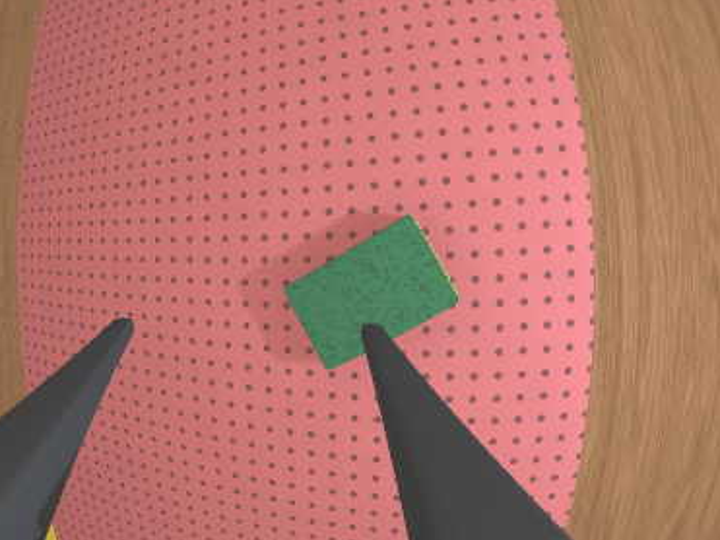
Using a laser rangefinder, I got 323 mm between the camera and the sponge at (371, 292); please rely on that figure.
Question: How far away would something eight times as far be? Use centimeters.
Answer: 258.4

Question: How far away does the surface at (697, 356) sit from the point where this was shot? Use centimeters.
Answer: 98.8

